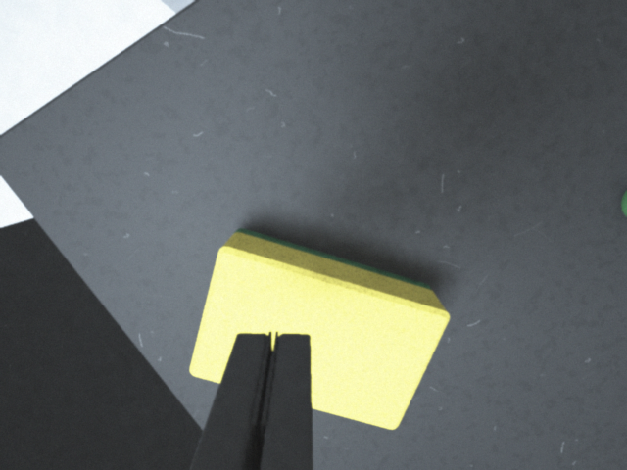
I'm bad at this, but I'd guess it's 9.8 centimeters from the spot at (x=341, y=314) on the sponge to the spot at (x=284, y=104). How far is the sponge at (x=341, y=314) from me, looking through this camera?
14.8 centimeters
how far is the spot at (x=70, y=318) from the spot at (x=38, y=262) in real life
7.2 centimeters
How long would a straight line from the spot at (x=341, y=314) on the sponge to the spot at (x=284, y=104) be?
9.4 centimeters
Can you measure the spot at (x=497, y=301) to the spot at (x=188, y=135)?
17 centimeters
